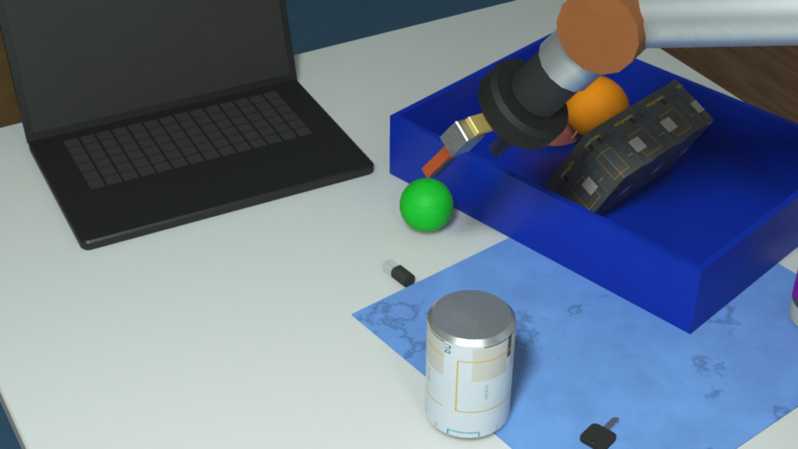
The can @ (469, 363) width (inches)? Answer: 2.8 inches
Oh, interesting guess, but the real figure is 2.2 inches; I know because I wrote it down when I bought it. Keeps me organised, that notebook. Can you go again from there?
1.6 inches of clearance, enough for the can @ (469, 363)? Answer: No
